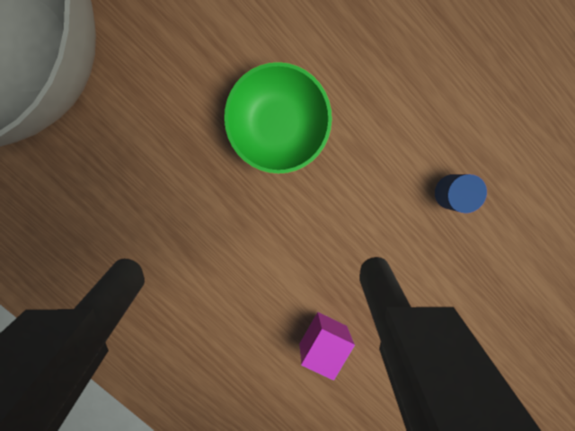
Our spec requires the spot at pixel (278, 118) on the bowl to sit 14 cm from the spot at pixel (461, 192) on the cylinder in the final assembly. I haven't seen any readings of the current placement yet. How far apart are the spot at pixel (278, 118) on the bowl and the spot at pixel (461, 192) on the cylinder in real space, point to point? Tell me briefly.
Somewhere around 17.6 cm.
